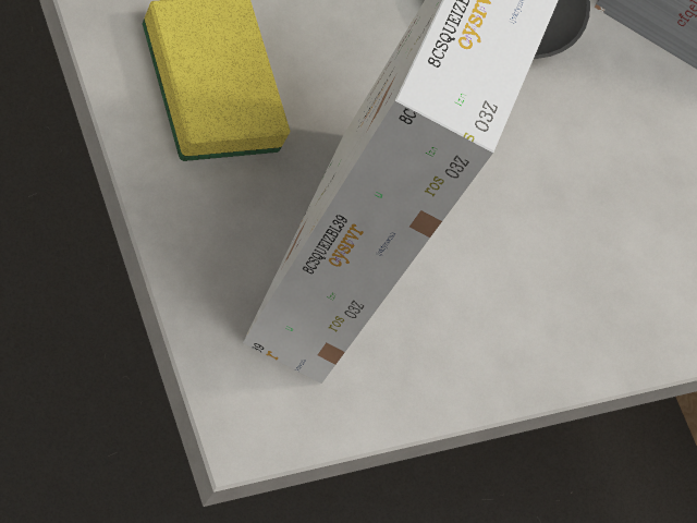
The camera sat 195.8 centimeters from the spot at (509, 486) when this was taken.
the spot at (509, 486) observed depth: 195.8 centimeters.
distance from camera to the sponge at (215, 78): 108.2 centimeters.
